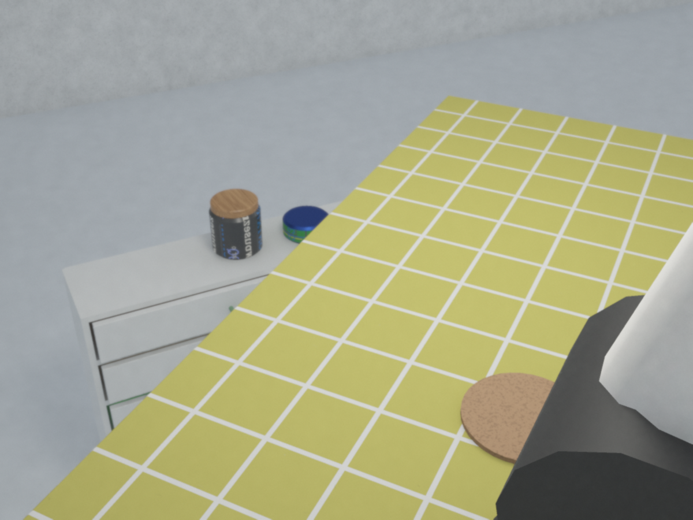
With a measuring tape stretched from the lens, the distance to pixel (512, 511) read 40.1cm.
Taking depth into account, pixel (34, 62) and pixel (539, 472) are 351.6cm apart.
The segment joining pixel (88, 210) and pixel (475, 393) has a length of 241.3cm.
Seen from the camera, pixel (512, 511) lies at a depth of 40.1cm.
